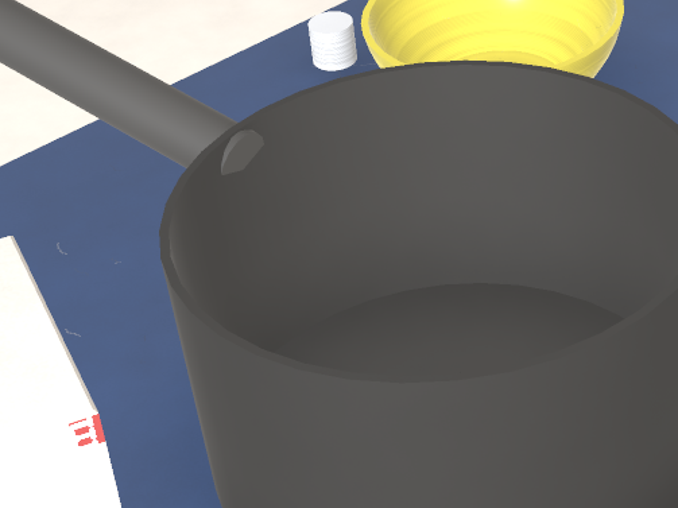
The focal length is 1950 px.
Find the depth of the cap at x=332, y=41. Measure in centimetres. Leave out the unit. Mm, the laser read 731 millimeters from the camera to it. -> 73.1
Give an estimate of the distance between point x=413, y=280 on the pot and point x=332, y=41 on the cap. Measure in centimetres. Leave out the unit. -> 14.8
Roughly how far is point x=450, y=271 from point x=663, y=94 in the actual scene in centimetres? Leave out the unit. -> 13.5
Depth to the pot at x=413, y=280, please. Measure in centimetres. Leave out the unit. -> 61.5
